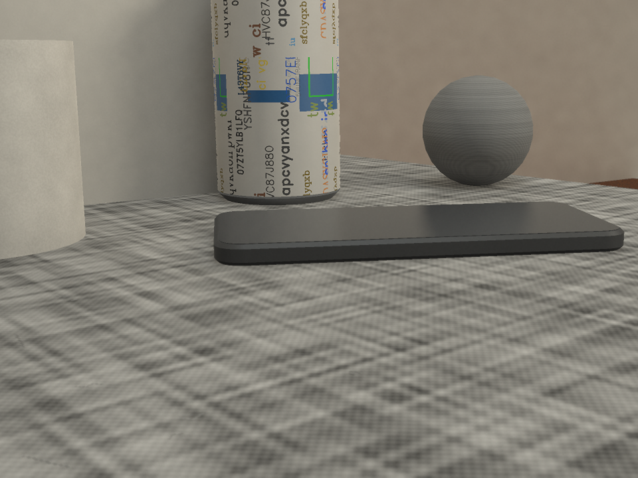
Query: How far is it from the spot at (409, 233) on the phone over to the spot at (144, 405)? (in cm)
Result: They're about 16.8 cm apart.
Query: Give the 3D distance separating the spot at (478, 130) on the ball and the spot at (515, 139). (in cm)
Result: Just about 2.2 cm.
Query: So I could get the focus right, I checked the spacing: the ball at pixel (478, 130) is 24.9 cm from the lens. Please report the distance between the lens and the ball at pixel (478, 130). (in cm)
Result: You said it's 24.9 cm.
